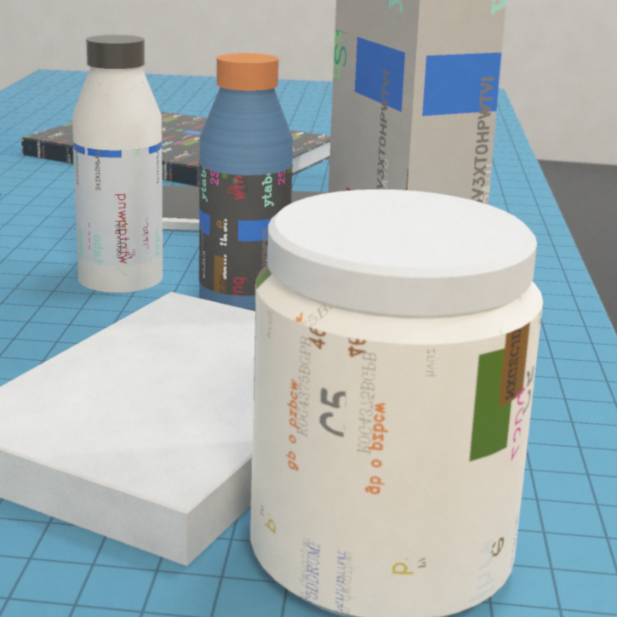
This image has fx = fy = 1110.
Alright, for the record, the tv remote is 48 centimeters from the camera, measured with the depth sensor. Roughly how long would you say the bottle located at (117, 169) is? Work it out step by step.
Distance from the camera ≈ 57.9 cm
Endpoints: (116, 35), (118, 292)
Size in the image = √((118 − 116)² + (292 − 35)²) = 257 px
True size = distance from the camera × size in the image / focal length = 57.9 × 257 / 1110 = 13.4 cm
